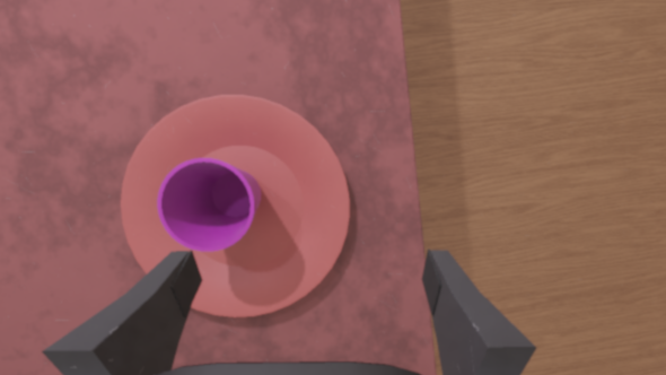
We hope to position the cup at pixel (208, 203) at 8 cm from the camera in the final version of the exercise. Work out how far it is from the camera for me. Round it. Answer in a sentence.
Its depth is about 33 cm.
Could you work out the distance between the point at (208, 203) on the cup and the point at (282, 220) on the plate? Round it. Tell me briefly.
Roughly 8 cm.
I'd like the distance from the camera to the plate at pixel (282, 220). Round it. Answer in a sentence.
The plate at pixel (282, 220) sits about 35 cm away.
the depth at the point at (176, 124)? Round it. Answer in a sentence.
That's 33 cm.
